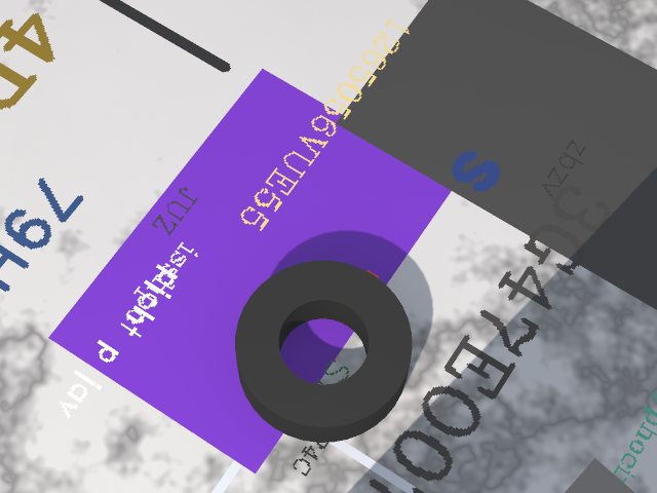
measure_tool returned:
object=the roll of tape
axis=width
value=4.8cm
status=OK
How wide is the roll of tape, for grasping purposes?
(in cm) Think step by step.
True span = 4.8 cm (your figure)
No estimate is needed, so the answer is 4.8 cm.
